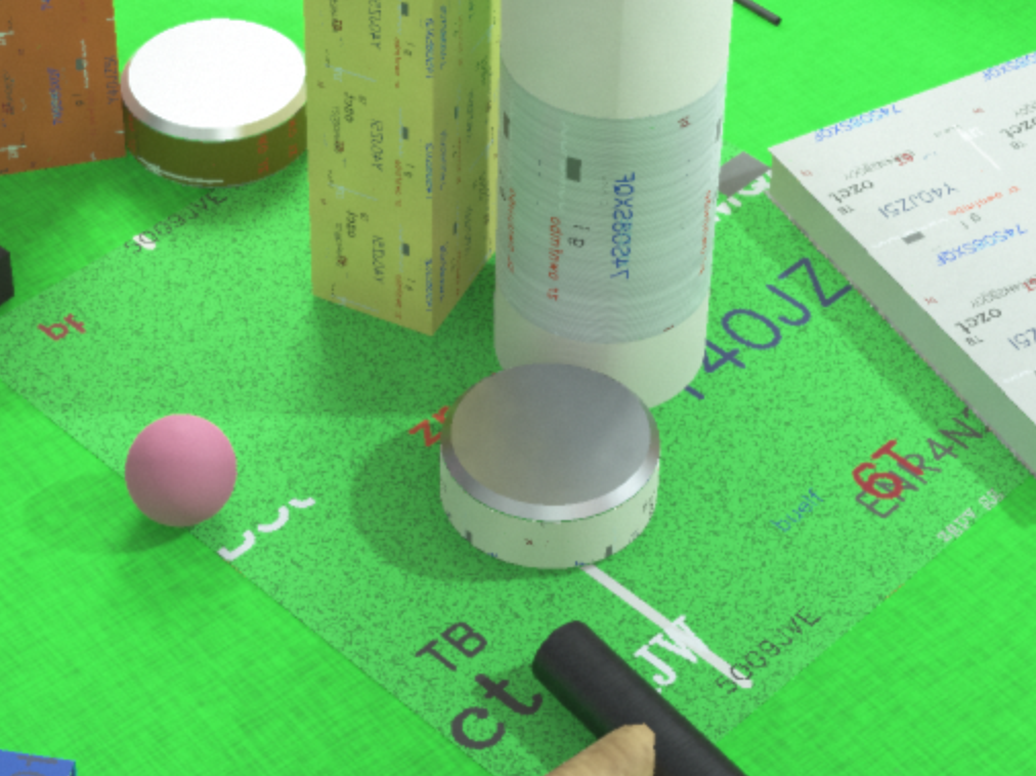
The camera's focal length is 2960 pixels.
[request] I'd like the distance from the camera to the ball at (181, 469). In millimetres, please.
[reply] 1114
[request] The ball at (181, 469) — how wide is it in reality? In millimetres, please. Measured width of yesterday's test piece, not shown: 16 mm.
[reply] 41
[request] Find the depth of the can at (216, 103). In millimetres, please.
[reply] 1291
